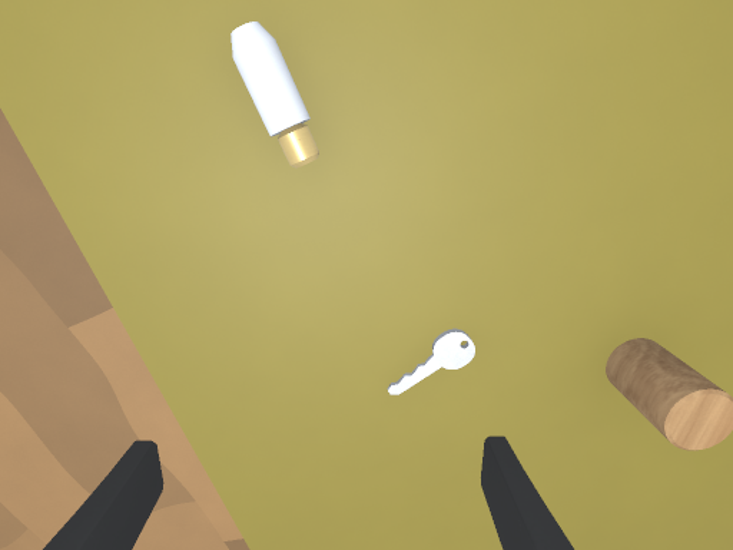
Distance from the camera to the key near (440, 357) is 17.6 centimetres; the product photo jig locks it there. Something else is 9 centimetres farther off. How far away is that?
26.6 centimetres

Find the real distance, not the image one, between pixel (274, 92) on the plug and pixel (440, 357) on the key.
11.3 centimetres

